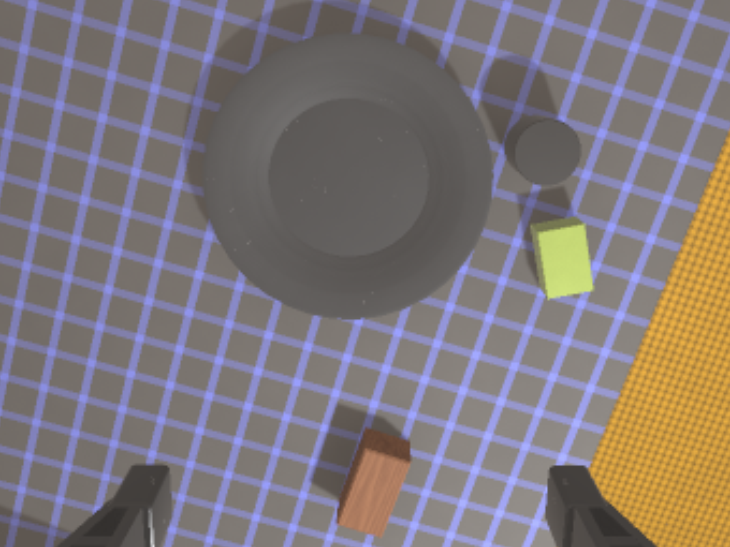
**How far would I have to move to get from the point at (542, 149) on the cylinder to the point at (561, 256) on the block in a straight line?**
0.074m

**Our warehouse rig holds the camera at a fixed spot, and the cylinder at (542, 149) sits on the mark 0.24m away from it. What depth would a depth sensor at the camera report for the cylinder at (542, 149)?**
0.24m

